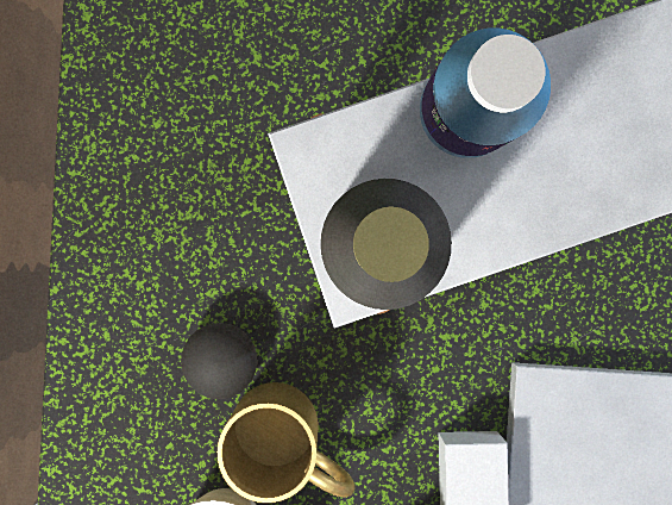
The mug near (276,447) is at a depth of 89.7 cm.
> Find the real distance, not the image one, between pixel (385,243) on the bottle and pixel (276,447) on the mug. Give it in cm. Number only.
46.6
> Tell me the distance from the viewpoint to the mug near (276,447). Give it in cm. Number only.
89.7
